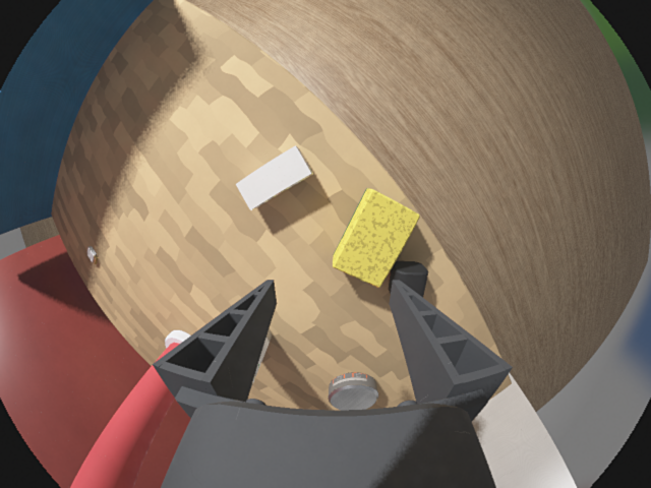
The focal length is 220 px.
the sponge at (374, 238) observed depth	0.225m
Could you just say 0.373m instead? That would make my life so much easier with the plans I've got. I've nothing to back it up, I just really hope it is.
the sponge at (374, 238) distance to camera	0.225m
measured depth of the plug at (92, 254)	0.291m
